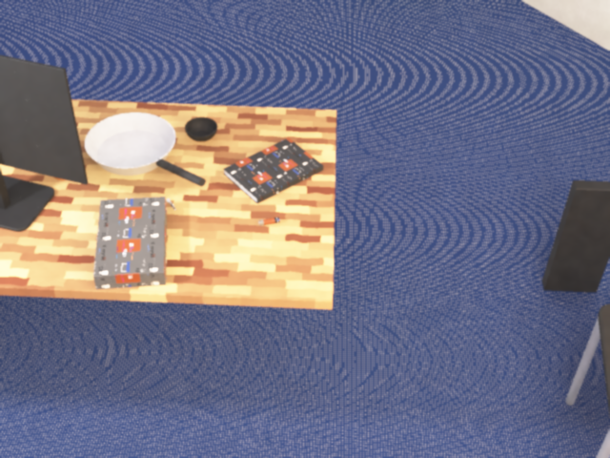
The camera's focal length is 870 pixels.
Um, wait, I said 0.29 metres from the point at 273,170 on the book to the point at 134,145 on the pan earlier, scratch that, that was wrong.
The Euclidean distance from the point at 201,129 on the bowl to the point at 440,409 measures 1.19 metres.
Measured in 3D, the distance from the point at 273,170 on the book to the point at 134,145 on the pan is 0.39 metres.
